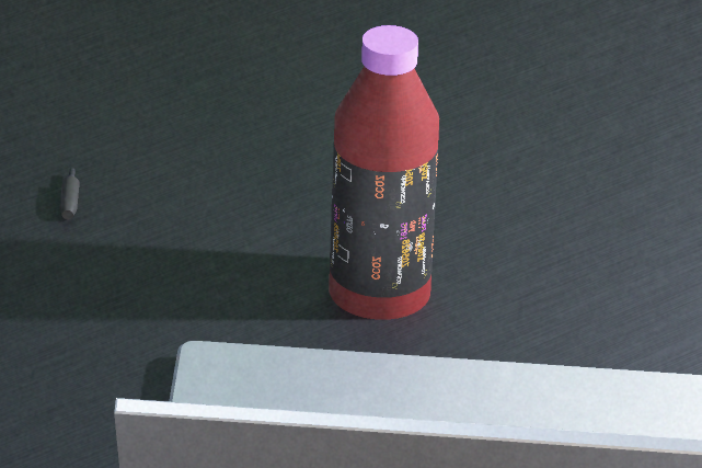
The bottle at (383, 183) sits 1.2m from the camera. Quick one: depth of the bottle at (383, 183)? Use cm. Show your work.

Depth ~ 120.0 cm (from the question)
There's nothing to calculate: the depth is 120.0 cm.
